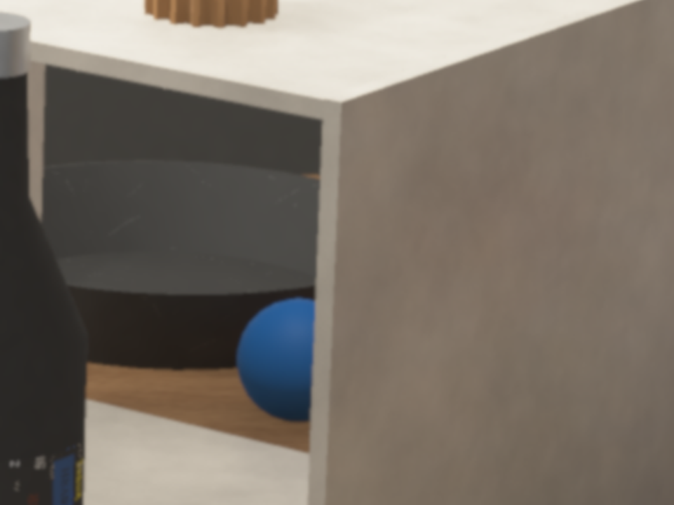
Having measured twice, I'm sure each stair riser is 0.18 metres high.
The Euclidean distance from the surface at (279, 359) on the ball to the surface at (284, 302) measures 0.03 metres.
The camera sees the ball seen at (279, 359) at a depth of 2.26 metres.
